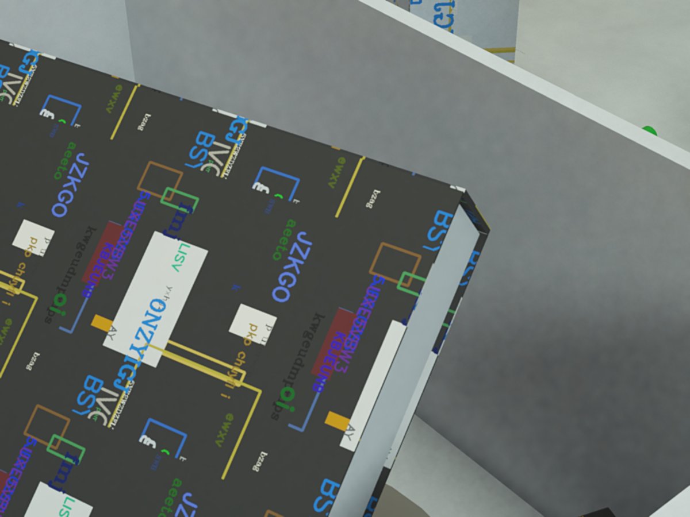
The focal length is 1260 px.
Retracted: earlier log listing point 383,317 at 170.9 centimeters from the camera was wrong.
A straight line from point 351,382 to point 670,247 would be 11.3 centimeters long.
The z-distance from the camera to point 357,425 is 29.2 centimeters.
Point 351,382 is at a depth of 29.5 centimeters.
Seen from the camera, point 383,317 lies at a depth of 29.7 centimeters.
